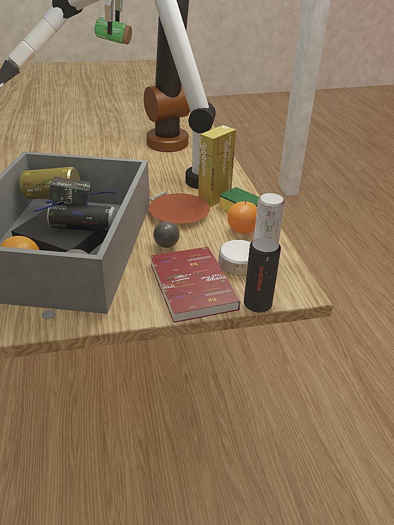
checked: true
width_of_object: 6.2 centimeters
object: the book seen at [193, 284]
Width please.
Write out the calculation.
True span = 6.2 cm (given)
Answer: 6.2 cm
